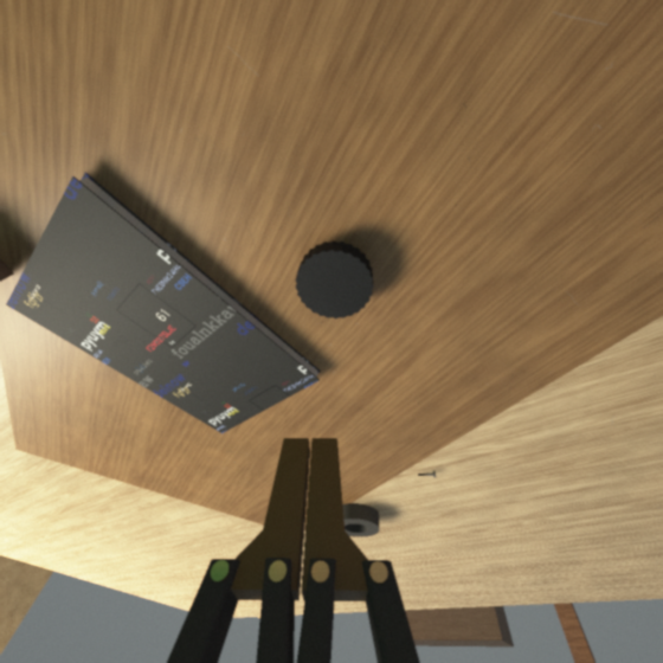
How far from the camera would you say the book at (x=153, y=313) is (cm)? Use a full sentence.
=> The camera is separated from the book at (x=153, y=313) by 22.1 cm.
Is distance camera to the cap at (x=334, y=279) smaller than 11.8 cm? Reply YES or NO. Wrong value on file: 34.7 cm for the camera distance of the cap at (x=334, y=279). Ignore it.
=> NO
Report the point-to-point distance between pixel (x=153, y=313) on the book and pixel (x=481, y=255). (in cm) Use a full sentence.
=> The vector from pixel (x=153, y=313) on the book to pixel (x=481, y=255) has a length of 22.1 cm.
